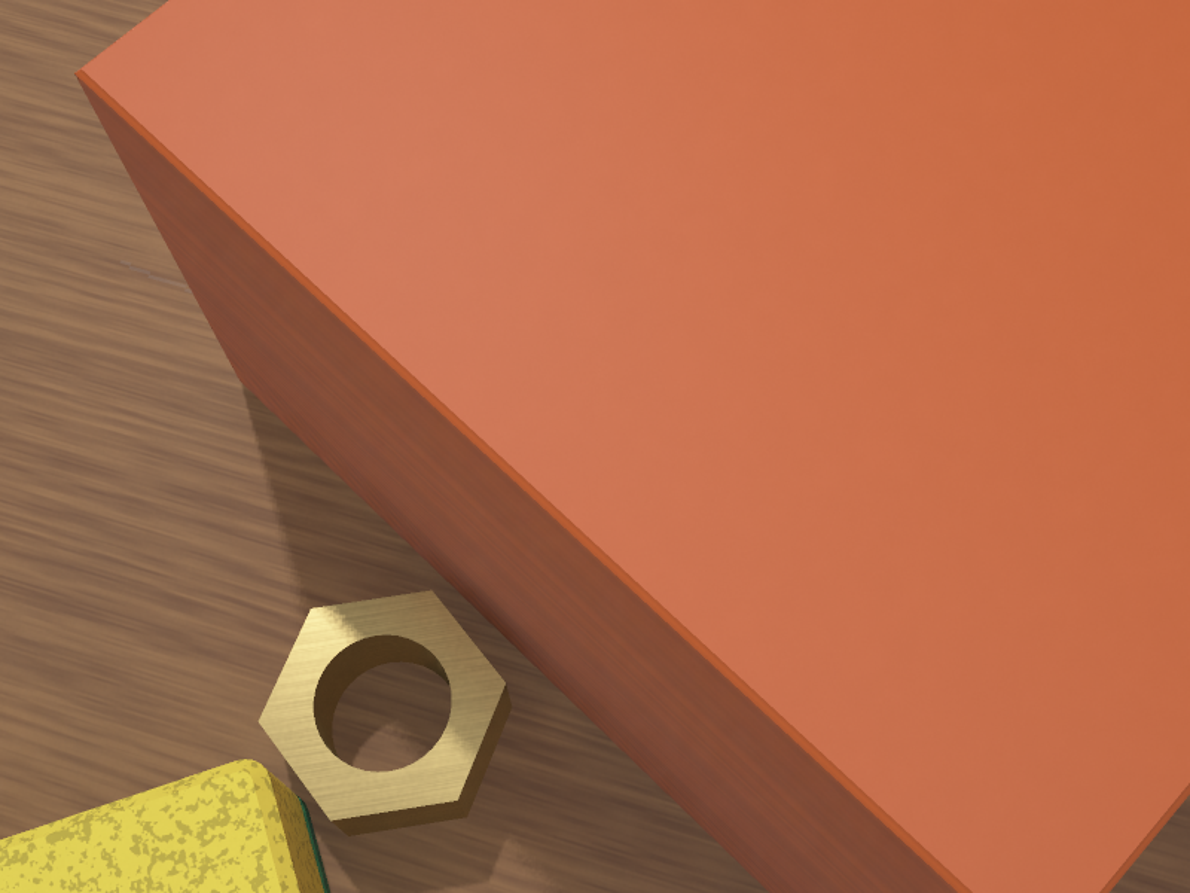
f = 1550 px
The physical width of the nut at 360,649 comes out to 3 cm.
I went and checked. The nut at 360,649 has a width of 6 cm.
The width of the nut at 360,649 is 6 cm.
